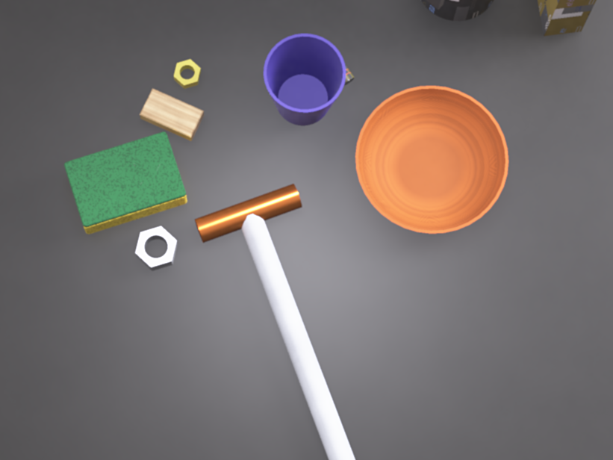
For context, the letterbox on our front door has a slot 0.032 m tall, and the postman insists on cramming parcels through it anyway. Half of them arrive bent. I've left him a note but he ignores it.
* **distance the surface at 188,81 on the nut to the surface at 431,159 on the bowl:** 0.27 m
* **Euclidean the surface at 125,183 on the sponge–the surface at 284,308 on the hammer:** 0.21 m
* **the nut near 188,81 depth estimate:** 2.12 m
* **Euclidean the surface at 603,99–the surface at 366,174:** 0.27 m
